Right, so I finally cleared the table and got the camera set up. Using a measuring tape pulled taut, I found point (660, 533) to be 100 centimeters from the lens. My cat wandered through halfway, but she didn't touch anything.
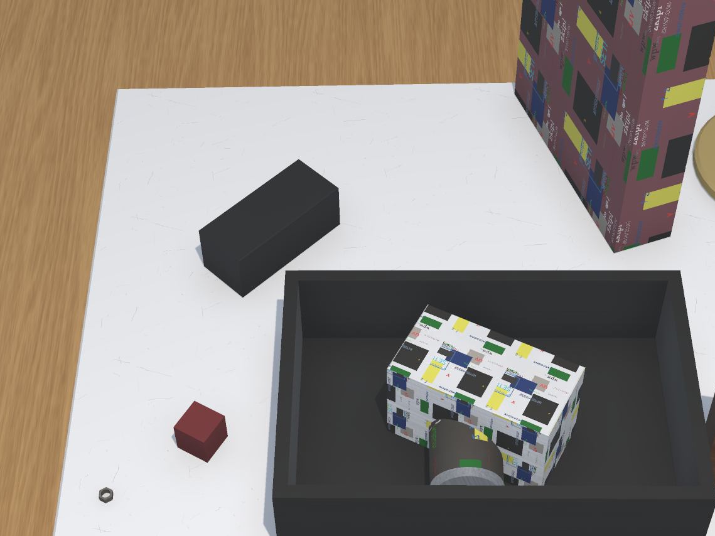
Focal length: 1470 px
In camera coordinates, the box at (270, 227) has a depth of 116.1 centimeters.
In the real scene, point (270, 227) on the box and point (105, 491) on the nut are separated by 24.5 centimeters, point to point.
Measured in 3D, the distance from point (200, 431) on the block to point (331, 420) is 9.9 centimeters.
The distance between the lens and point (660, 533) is 100 centimeters.
